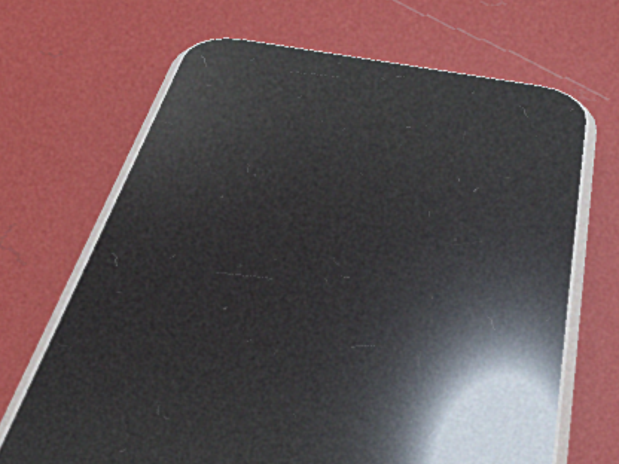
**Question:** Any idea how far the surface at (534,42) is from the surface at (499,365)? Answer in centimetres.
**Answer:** 9.9 centimeters

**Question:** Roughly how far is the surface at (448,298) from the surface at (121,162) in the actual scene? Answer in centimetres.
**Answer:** 6.4 centimeters

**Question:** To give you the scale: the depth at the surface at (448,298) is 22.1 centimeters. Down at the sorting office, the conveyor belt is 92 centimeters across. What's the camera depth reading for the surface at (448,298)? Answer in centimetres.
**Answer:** 22.1 centimeters

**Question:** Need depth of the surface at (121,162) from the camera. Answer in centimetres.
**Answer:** 25.5 centimeters

